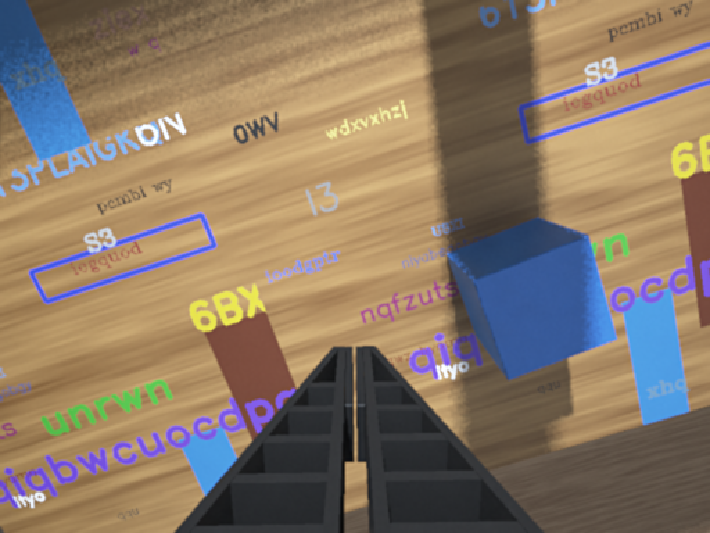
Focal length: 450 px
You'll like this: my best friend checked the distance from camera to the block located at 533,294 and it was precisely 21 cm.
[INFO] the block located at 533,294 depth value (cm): 21
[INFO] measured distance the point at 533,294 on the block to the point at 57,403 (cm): 28.7
